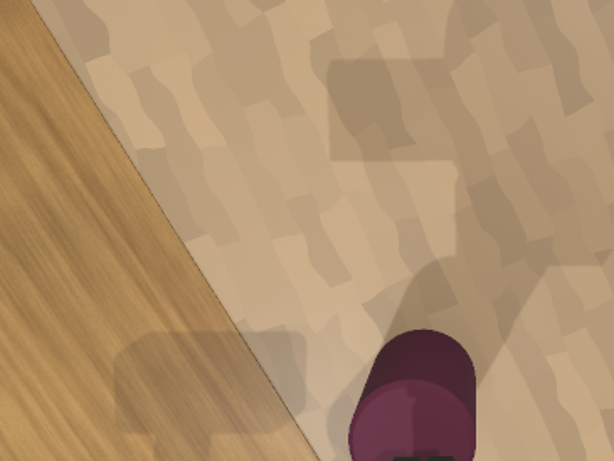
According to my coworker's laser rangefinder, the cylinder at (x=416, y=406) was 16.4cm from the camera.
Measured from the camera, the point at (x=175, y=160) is 21cm away.
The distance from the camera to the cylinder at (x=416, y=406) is 16.4cm.
